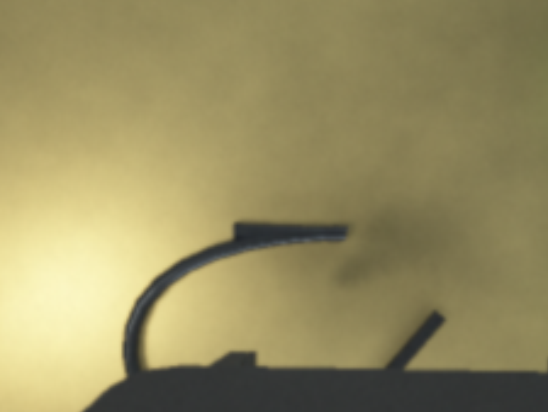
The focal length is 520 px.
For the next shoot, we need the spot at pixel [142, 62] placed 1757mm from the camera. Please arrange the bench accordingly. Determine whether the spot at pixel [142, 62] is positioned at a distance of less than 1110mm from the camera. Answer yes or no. yes
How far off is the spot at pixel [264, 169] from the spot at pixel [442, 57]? 83mm
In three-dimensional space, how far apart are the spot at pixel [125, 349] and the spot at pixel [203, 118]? 99mm
